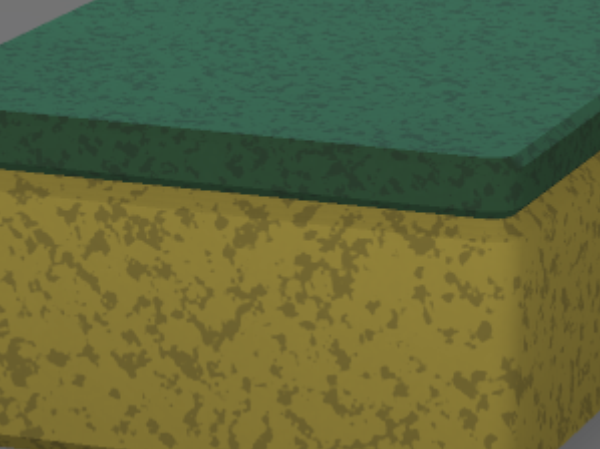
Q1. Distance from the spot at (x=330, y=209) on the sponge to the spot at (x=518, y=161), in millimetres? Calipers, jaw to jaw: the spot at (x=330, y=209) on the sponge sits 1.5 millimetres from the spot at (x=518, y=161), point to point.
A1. Roughly 19 millimetres. The 1.5 millimetres figure must have the wrong number or unit.

